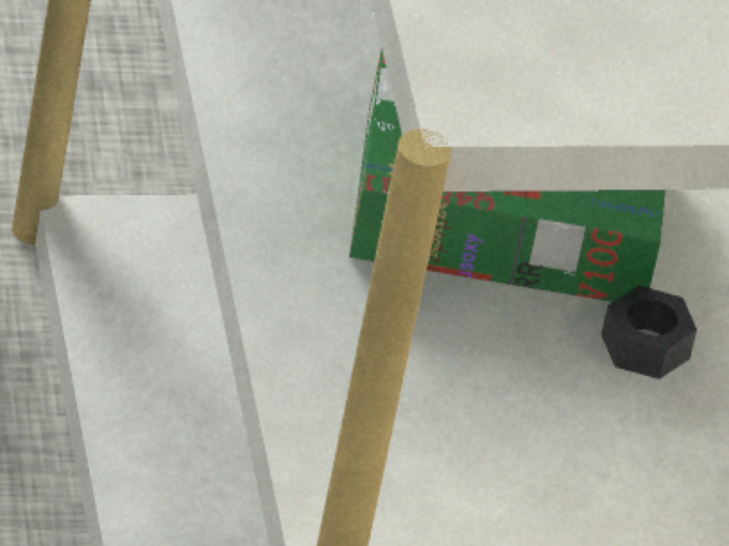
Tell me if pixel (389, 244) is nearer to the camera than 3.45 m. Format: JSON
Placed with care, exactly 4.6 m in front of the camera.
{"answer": false}
